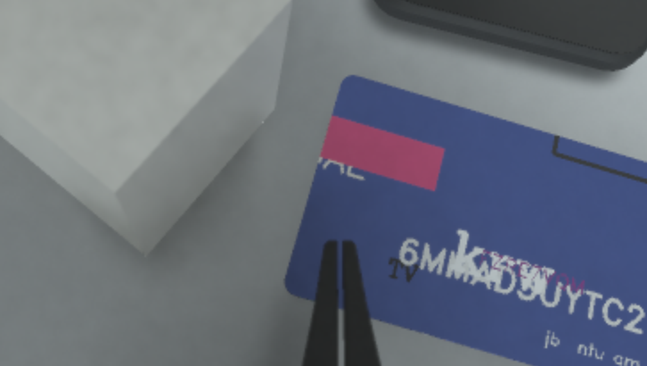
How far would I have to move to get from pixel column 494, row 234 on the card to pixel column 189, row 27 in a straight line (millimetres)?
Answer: ~93 mm
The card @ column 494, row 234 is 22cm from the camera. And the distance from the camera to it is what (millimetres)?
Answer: 220 mm
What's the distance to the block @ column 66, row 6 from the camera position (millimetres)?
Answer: ~156 mm
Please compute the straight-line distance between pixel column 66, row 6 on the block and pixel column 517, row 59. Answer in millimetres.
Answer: ~124 mm
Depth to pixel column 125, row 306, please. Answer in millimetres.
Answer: ~208 mm
